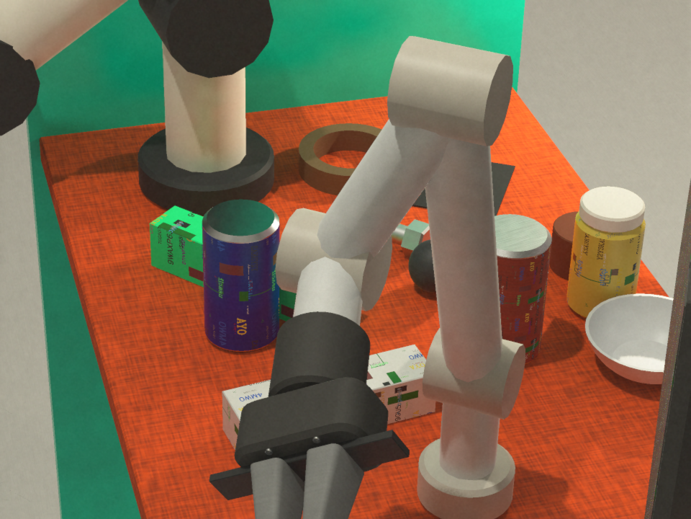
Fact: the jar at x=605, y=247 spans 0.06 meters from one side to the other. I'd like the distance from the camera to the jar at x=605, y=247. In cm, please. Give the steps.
Actual span = 6.0 cm (from the question)
Opposite edges: (572, 249), (641, 257)
Apparent span = sqrt((641 - 572)**2 + (257 - 249)**2) = 69 px
Focal length ~ 1800 px
Depth = focal length * actual span / apparent span = 1800 * 6.0 / 69 = 156.5 cm
